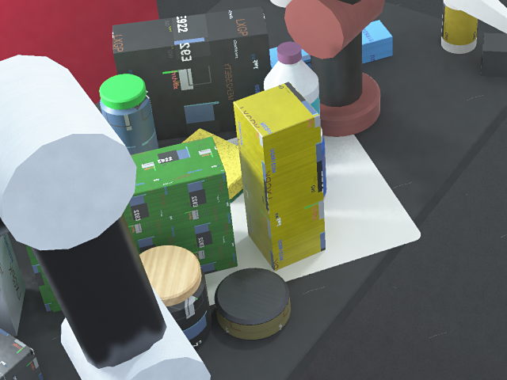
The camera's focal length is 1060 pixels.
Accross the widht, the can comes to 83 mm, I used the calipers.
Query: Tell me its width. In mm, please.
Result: 83 mm
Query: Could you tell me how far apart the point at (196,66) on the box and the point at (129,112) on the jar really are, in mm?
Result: 116 mm
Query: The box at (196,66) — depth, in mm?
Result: 1375 mm
